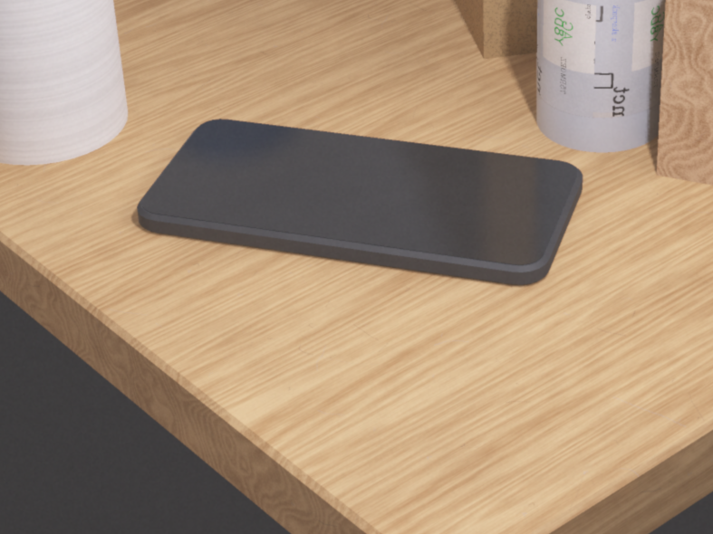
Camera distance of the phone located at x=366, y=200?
Approximately 65.5 centimetres.

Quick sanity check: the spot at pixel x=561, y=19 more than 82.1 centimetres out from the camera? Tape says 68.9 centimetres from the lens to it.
no

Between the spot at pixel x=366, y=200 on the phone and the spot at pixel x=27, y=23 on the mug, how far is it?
14.4 centimetres

